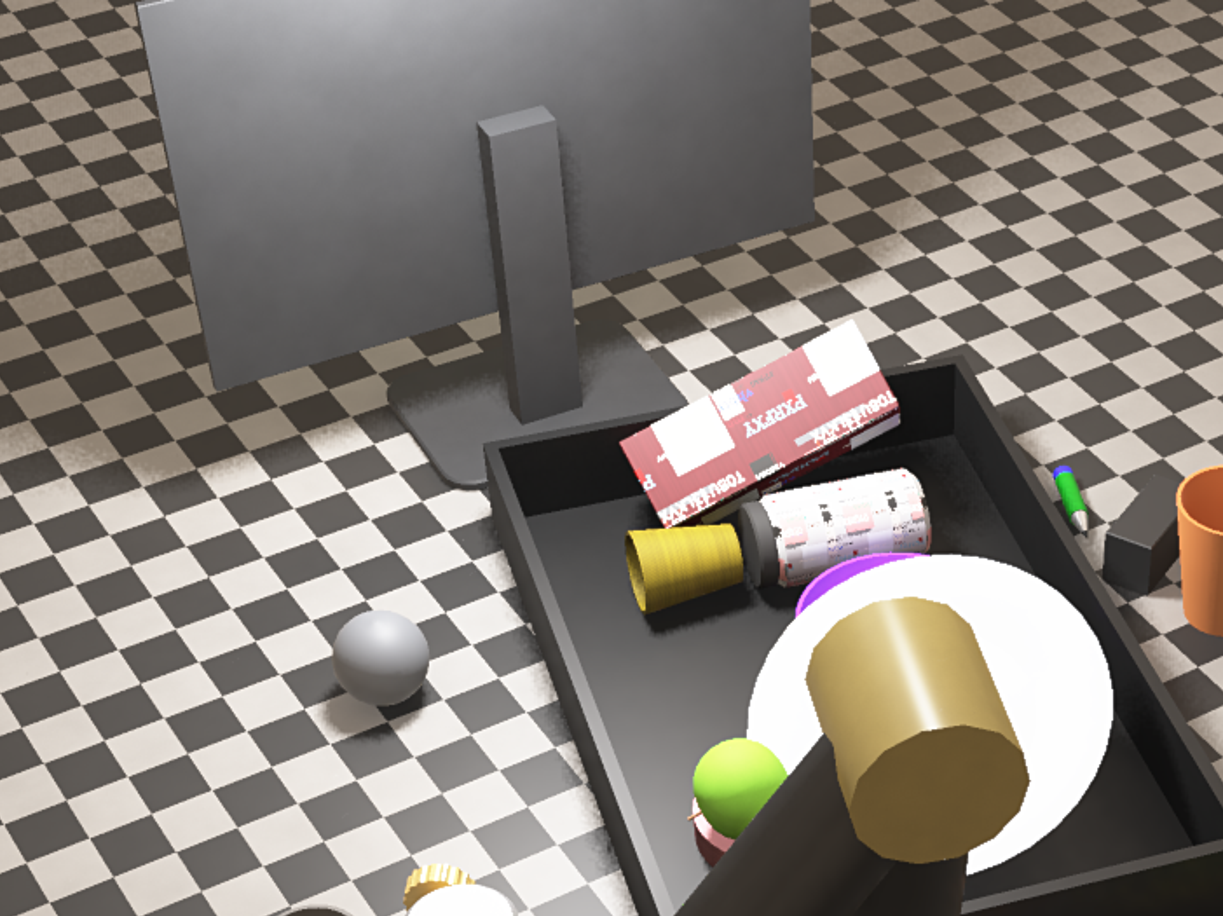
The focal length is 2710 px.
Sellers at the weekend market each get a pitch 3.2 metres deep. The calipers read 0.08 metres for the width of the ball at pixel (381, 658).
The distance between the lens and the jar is 2.43 metres.
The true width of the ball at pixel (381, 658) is 0.08 metres.
